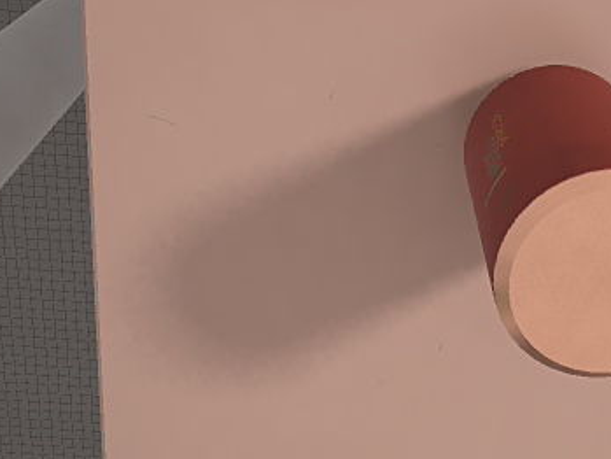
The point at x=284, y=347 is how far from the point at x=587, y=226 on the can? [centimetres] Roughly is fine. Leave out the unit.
19

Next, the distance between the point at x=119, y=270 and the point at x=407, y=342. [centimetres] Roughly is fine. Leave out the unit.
12

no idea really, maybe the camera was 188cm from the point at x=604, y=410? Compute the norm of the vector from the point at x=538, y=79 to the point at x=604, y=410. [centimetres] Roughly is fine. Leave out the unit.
16

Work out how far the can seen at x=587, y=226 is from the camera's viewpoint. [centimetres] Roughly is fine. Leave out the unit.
30

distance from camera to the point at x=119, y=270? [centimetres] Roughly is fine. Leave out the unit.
45

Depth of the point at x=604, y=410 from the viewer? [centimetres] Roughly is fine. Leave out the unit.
46

